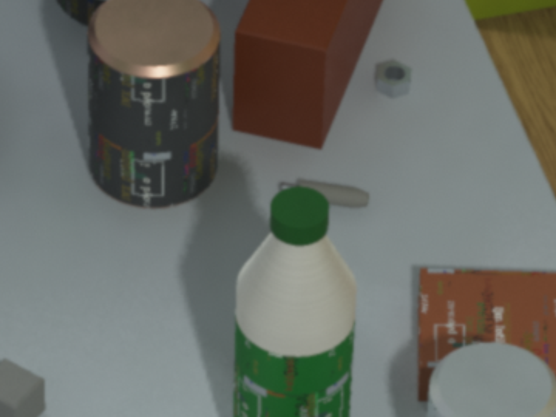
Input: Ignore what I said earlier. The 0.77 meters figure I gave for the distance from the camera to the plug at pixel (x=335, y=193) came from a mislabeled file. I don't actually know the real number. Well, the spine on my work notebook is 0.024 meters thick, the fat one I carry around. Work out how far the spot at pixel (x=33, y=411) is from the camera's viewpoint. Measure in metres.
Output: 2.29
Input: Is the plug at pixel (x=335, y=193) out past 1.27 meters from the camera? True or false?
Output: true
